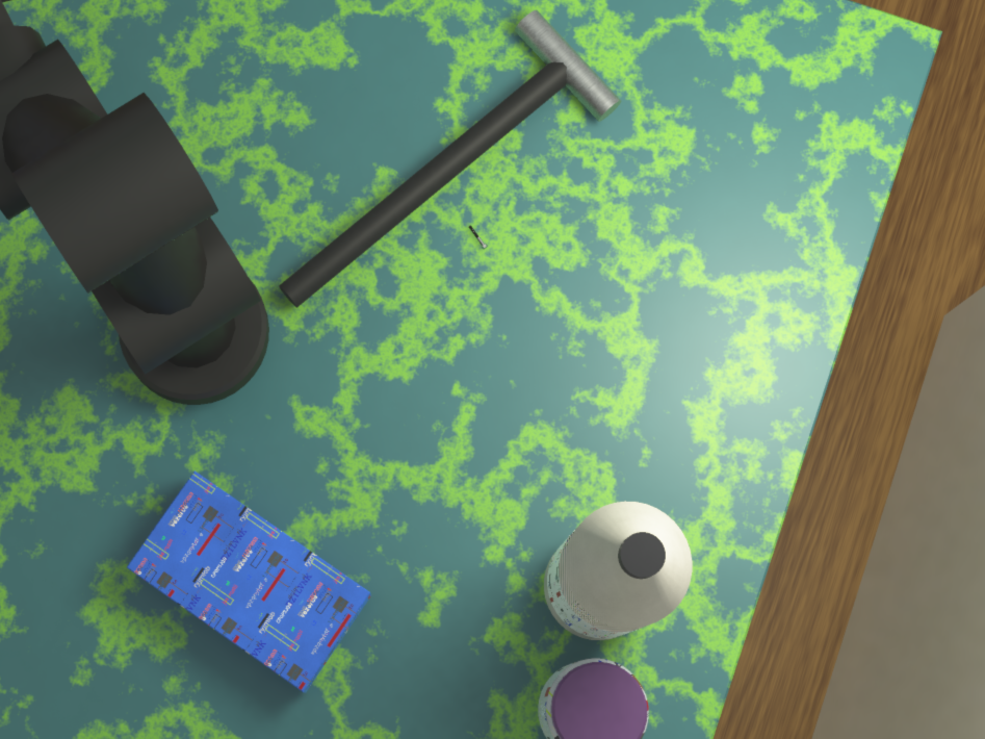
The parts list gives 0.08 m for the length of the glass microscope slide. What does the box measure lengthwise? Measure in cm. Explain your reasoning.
Distance ~ 150.7 cm
Edge pixels: (161, 519), (338, 643)
Size in the image = sqrt((338 - 161)**2 + (643 - 519)**2) = 216 px
Focal length ~ 1870 px
Actual size = distance * size in the image / focal length = 150.7 * 216 / 1870 = 17.4 cm
